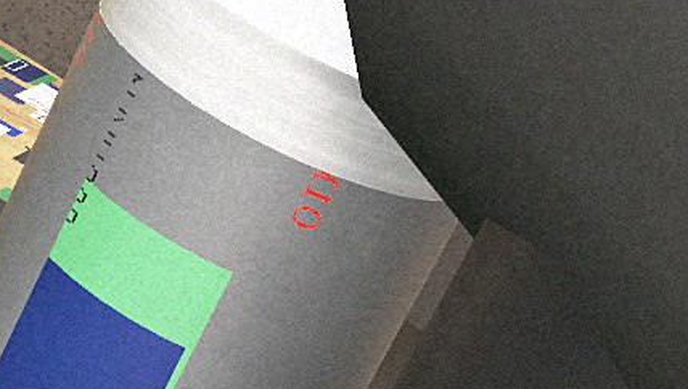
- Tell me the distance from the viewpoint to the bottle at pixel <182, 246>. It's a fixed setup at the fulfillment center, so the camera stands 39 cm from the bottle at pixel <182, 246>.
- 39 cm, going by the figure you gave.
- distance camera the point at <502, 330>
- Depth: 26 cm.
